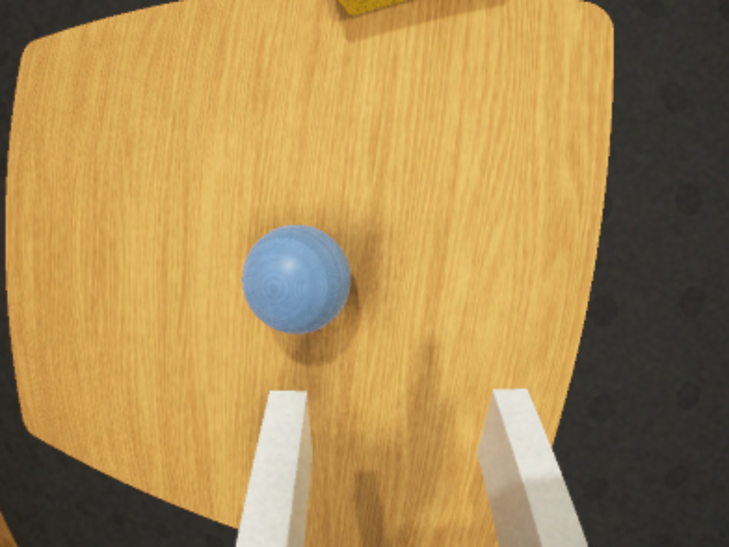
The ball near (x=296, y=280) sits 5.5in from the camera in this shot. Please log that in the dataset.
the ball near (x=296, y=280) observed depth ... 5.5in.
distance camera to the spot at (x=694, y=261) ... 5.6in.
